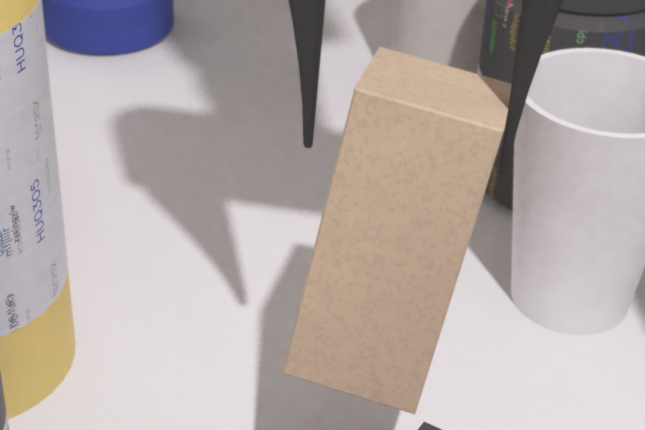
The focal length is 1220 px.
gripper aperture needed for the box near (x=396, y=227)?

0.047 m

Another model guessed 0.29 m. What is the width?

0.047 m

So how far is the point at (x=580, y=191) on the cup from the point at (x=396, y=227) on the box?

0.114 m

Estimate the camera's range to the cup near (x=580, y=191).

0.468 m

